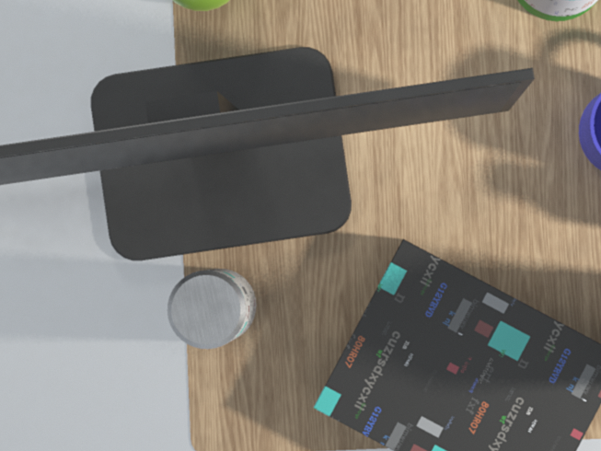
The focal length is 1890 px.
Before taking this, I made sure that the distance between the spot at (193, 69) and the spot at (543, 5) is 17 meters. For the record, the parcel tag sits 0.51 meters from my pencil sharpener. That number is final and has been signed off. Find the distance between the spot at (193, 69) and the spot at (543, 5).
It looks closer to 0.32 meters, so I'd double-check that 17 meters.
